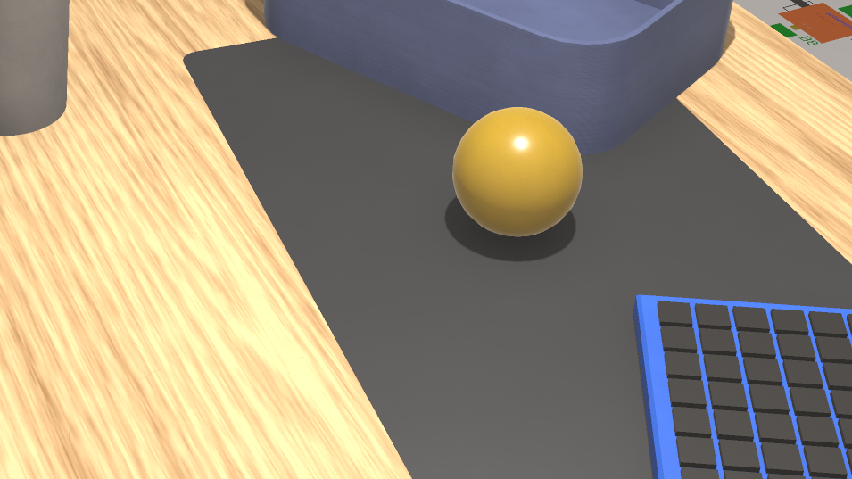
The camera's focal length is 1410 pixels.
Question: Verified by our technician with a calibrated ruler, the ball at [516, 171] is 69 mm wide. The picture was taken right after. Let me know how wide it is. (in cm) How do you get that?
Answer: True size ≈ 6.9 cm (from the question)
No estimate is needed, so the answer is 6.9 cm.
